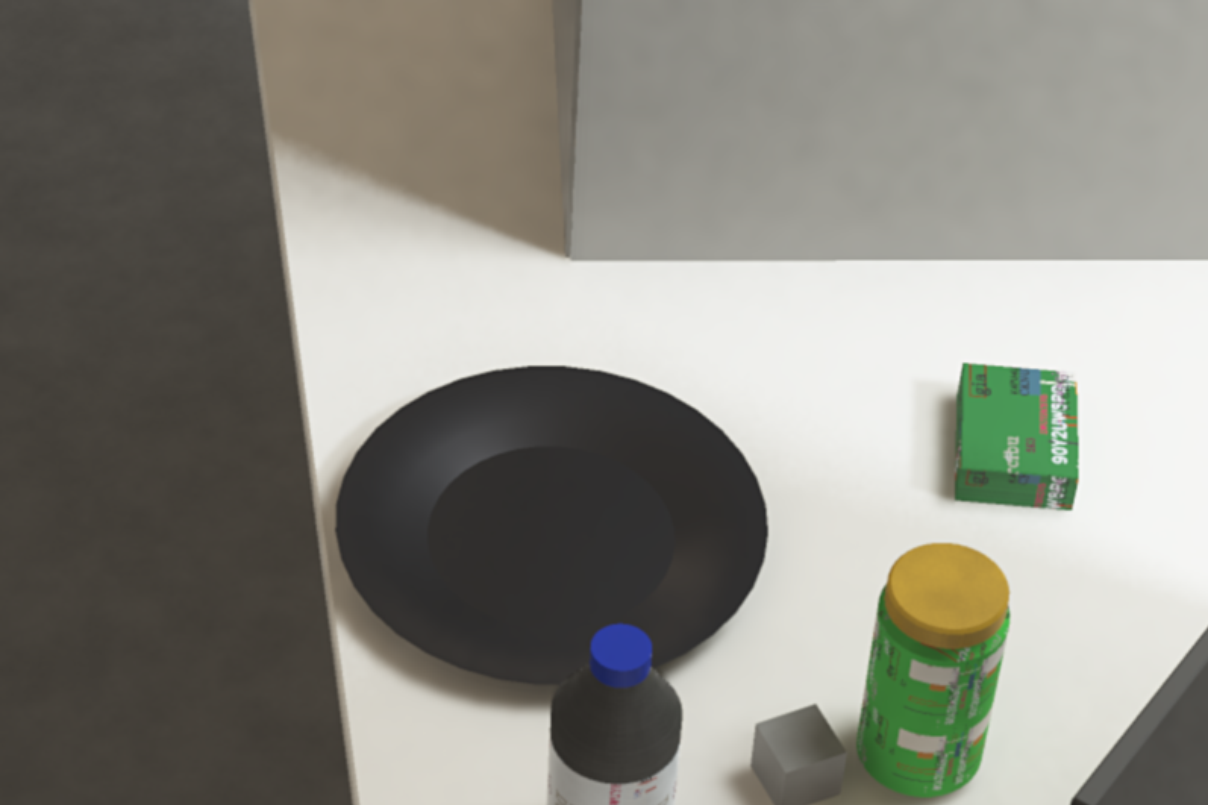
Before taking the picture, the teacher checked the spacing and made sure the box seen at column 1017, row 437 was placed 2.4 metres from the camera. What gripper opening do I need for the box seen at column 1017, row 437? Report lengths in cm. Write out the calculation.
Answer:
Depth ≈ 240.0 cm, as given
Edges: (956, 431), (1077, 441)
Size in pixels = √((1077 - 956)² + (441 - 431)²) = 121 px
Focal length ≈ 3300 px
Physical size = depth × size in pixels / focal length = 240.0 × 121 / 3300 = 8.8 cm
